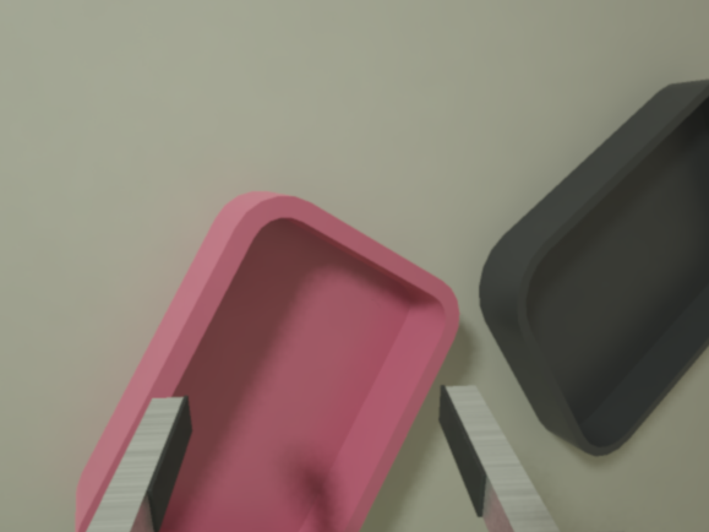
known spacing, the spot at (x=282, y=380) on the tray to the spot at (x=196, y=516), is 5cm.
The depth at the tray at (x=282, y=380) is 16cm.
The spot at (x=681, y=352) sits 25cm from the camera.
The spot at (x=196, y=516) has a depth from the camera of 16cm.
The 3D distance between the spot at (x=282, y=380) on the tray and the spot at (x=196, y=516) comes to 5cm.
